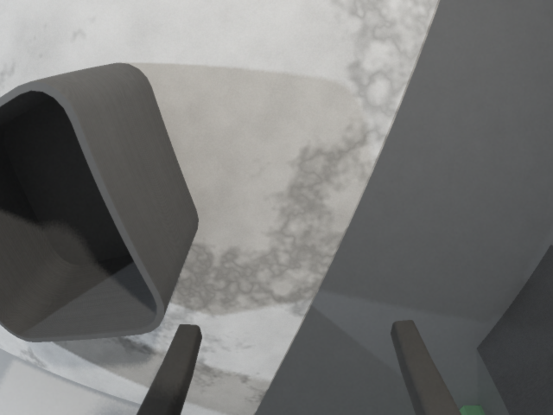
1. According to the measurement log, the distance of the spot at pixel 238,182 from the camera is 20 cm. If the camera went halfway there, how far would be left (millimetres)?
100 mm
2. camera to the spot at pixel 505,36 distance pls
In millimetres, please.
Around 713 mm
